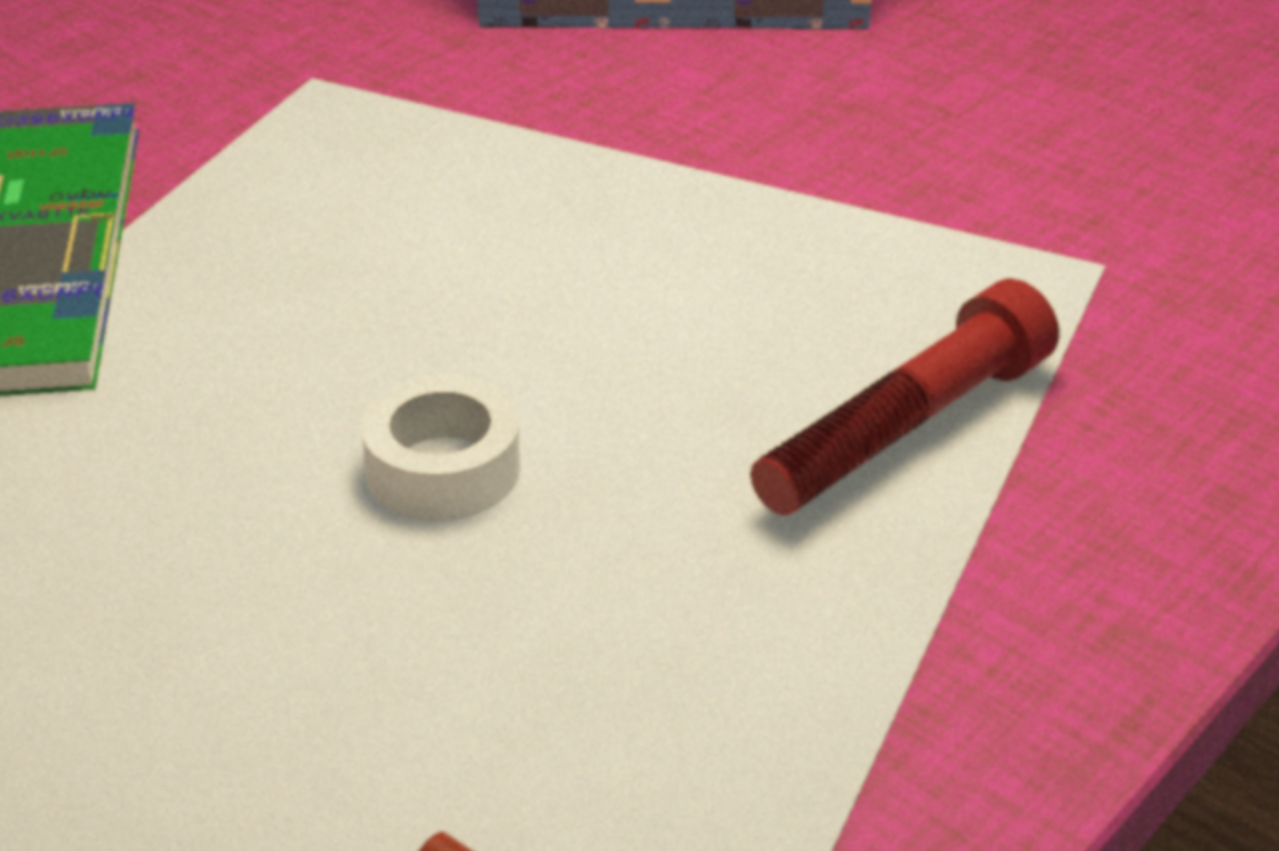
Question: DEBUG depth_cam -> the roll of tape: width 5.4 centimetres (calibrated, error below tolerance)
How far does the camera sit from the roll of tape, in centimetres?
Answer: 67.8 centimetres.

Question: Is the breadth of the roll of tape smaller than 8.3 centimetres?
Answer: Yes.

